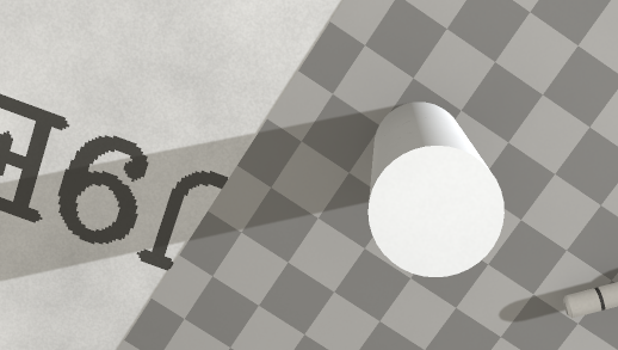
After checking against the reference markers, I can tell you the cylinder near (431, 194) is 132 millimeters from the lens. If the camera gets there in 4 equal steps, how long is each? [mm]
33 millimeters
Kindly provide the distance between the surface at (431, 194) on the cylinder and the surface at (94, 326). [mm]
Around 130 millimeters
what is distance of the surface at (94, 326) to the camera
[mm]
Around 222 millimeters
